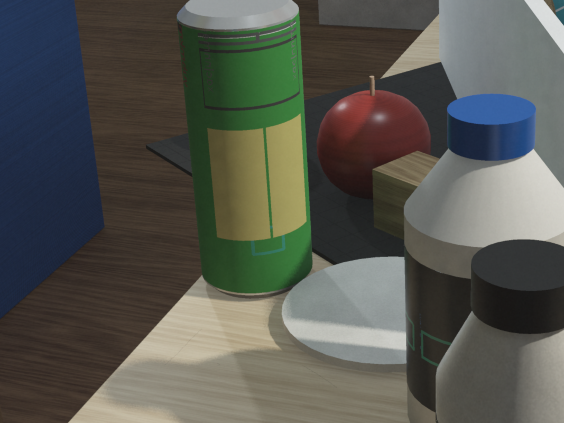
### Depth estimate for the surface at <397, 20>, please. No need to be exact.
333 cm.

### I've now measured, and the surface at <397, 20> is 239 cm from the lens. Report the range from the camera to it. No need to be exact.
239 cm.

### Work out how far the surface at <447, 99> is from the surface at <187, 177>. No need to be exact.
125 cm.

